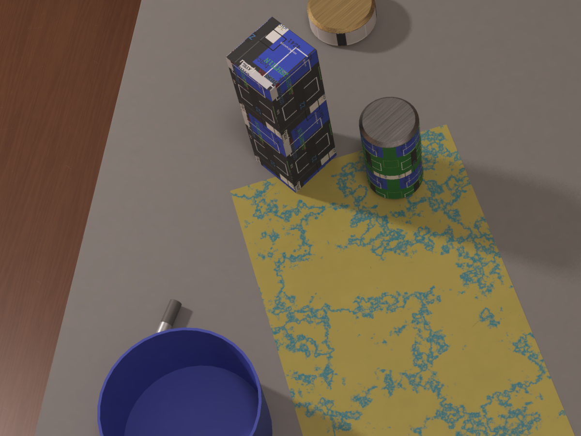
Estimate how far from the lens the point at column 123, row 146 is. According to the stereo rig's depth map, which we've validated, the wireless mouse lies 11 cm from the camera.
The range from the camera to the point at column 123, row 146 is 159 cm.
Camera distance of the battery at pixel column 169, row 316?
The battery at pixel column 169, row 316 is at a depth of 146 cm.
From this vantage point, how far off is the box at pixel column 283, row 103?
Seen from the camera, the box at pixel column 283, row 103 lies at a depth of 138 cm.
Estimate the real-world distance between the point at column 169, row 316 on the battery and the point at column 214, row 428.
In the real scene, the point at column 169, row 316 on the battery and the point at column 214, row 428 are separated by 14 cm, point to point.
